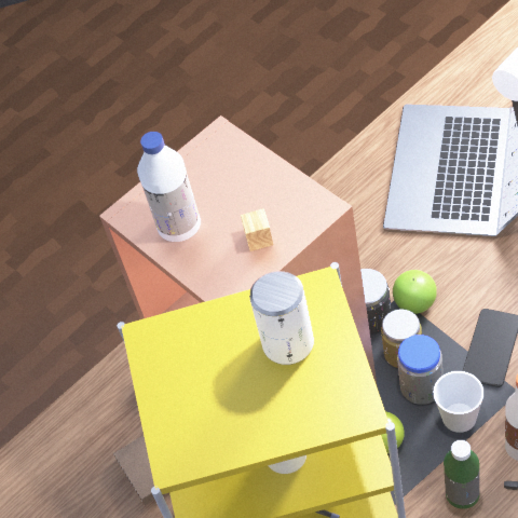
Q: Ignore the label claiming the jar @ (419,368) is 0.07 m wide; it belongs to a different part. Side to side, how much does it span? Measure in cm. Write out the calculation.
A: Depth: about 222.6 cm
Edge pixels: (399, 370), (442, 368)
Apparent size = sqrt((442 - 399)^2 + (370 - 368)^2) = 43 px
Focal length: about 1280 px
Physical size = depth * apparent size / focal length = 222.6 * 43 / 1280 = 7.5 cm
